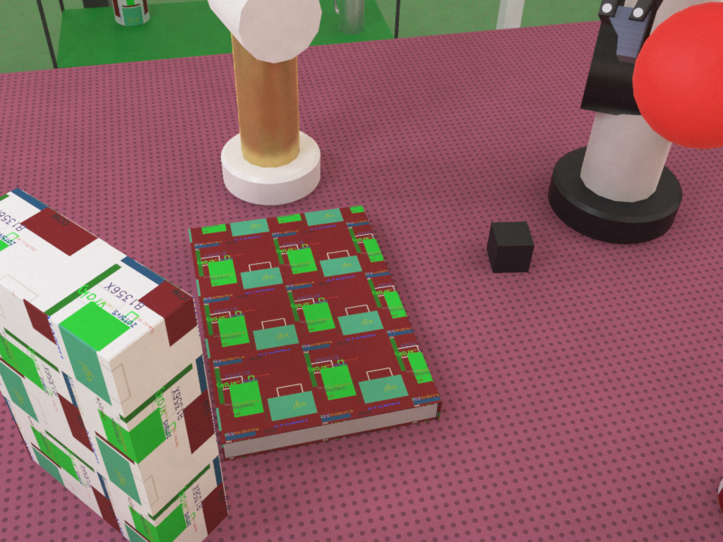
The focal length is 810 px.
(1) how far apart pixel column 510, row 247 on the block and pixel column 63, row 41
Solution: 166.4 cm
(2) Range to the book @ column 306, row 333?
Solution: 67.3 cm
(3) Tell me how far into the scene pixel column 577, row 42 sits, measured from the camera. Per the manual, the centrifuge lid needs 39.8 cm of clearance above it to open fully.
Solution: 110.8 cm
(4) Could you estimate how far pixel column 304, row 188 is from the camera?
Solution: 83 cm
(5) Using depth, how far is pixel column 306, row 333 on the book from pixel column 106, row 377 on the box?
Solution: 28.1 cm
